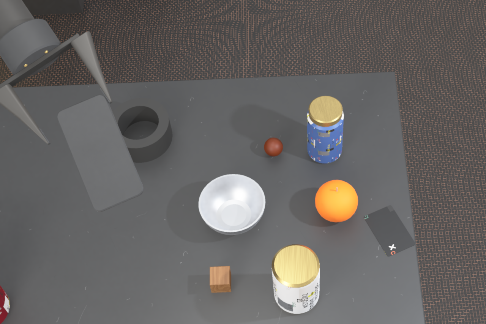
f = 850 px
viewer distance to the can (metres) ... 1.3
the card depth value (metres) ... 1.45
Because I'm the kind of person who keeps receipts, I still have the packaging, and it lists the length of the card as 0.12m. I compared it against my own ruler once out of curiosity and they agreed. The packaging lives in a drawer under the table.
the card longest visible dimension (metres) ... 0.12
